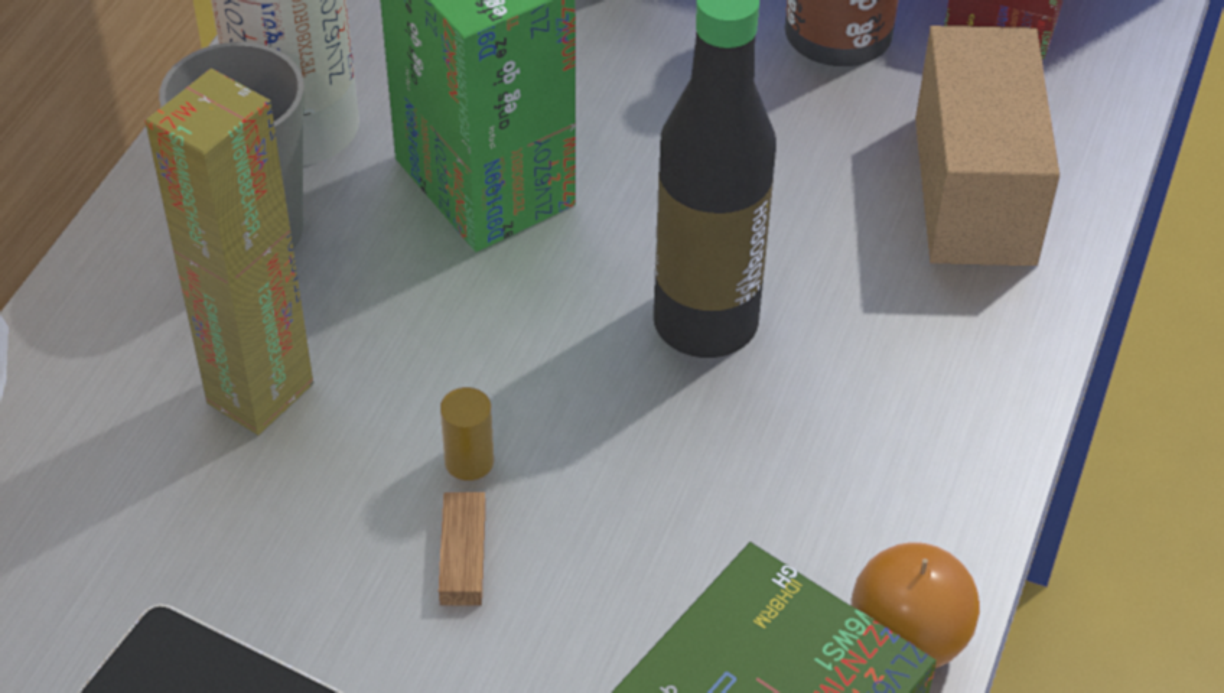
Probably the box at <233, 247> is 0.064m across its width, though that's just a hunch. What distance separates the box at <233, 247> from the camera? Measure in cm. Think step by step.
Physical size ≈ 5.8 cm
Edge pixels: (176, 264), (290, 239)
Size in the image = √((290 − 176)² + (264 − 239)²) = 117 px
Focal length ≈ 2080 px
Distance from the camera = focal length × physical size / size in the image = 2080 × 5.8 / 117 = 103.1 cm
